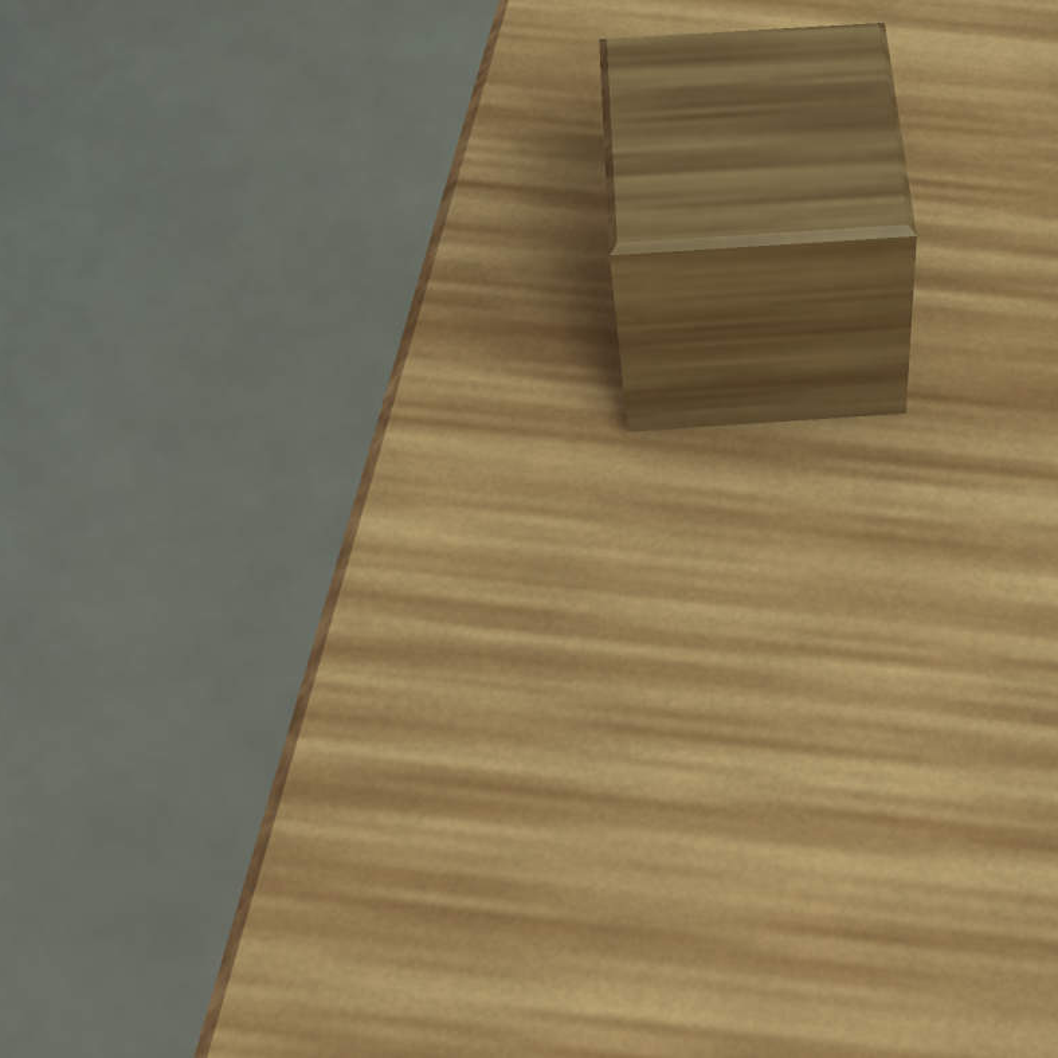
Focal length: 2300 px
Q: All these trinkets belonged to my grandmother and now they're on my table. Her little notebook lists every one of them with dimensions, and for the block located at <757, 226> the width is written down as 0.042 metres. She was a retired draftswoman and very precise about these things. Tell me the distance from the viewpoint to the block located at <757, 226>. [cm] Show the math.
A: Actual span: about 4.2 cm (given)
Edges: (608, 235), (914, 215)
Apparent span = sqrt((914 - 608)^2 + (235 - 215)^2) = 307 px
Distance from the camera = focal length * actual span / apparent span = 2300 * 4.2 / 307 = 31.5 cm
